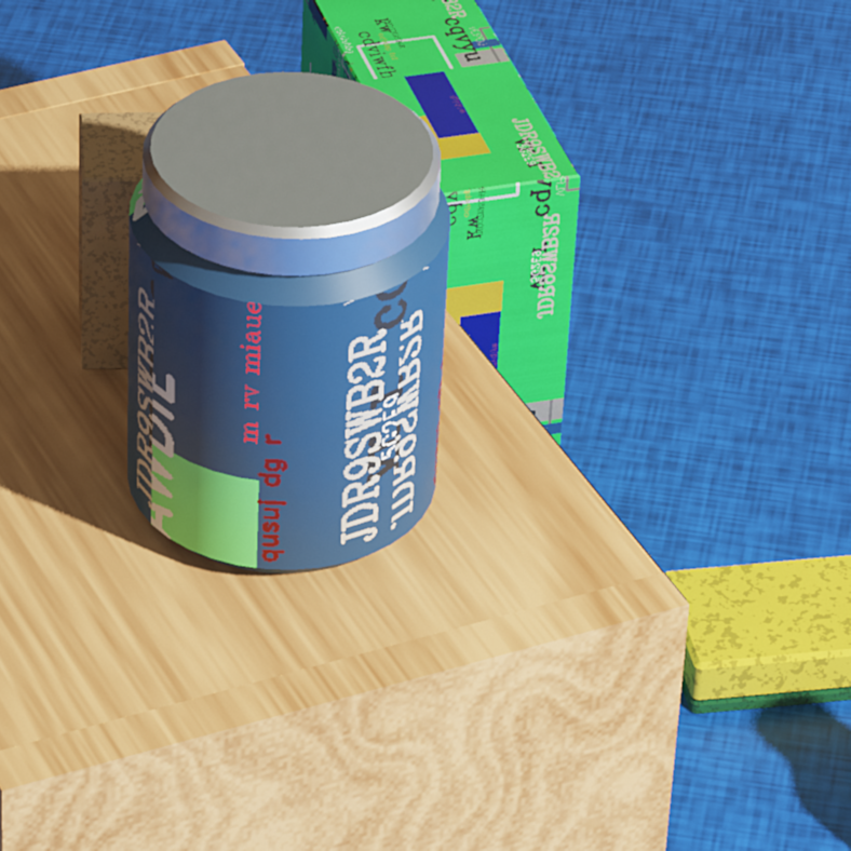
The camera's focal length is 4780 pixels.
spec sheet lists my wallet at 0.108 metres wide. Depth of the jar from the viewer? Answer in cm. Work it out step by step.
True size ≈ 8.0 cm
Endpoints: (129, 321), (444, 324)
Apparent size = √((444 - 129)² + (324 - 321)²) = 315 px
Depth = focal length × true size / apparent size = 4780 × 8.0 / 315 = 121.4 cm
